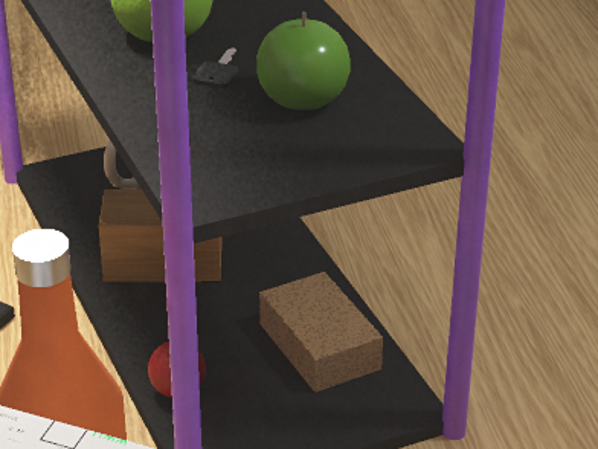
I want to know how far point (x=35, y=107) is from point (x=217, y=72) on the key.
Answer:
About 475 mm.
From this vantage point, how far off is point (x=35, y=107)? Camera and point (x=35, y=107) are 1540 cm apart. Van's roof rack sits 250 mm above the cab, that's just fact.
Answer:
About 1540 mm, going by the photo. Is 1540 cm a typo?
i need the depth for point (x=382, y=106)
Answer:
About 1080 mm.
